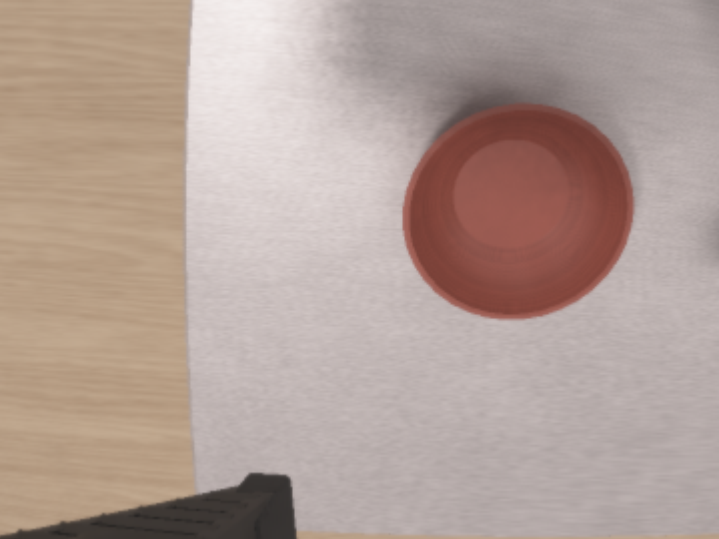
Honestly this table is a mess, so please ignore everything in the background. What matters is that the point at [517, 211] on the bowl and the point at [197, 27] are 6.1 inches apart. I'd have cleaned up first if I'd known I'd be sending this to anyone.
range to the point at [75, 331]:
45.2 inches
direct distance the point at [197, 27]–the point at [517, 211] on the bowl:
6.1 inches
